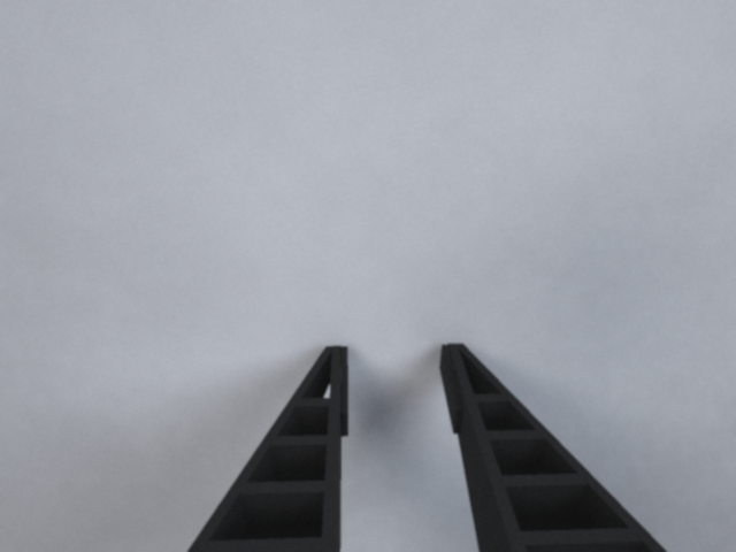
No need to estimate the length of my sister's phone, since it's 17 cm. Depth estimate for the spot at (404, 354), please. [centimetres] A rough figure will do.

About 14 cm.

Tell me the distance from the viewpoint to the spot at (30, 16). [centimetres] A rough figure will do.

About 9 cm.

